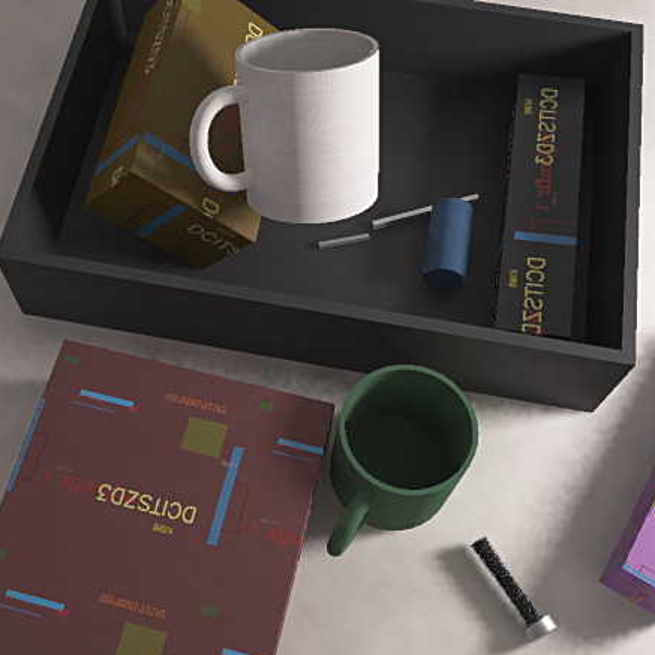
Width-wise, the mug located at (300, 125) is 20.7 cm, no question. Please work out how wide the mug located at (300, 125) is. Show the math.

Physical span ≈ 20.7 cm, as given
Answer: 20.7 cm
